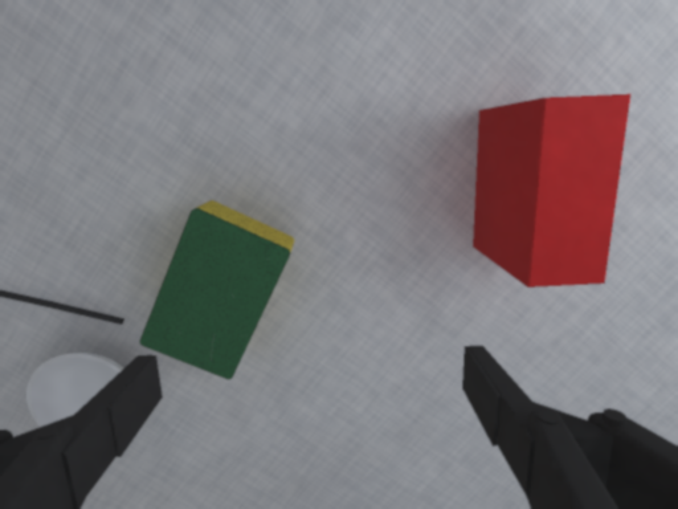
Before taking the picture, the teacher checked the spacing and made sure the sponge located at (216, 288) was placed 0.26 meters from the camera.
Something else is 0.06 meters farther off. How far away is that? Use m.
0.32 meters

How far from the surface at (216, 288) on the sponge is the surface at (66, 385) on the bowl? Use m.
0.162 meters

